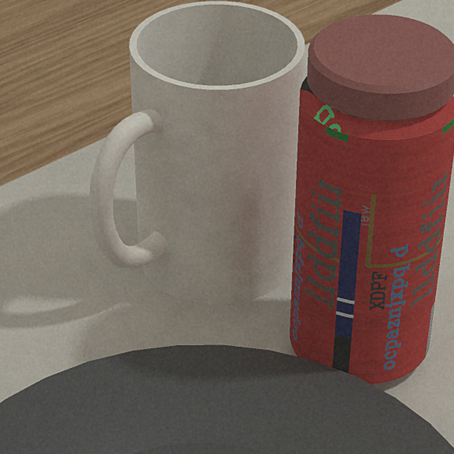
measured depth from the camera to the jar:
53 cm.
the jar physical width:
6 cm.
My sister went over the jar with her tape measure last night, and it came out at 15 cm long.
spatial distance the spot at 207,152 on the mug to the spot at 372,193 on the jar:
9 cm.
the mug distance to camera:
60 cm.
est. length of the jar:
15 cm.
